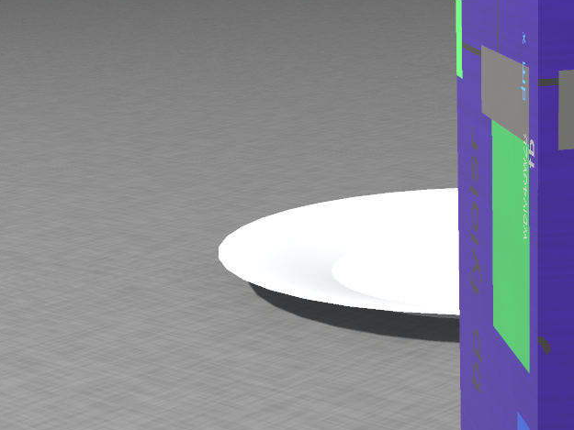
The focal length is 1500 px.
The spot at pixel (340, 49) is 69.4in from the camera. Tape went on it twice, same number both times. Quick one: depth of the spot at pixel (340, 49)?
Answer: 69.4in
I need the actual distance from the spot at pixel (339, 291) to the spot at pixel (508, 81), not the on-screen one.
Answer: approximately 12.8in
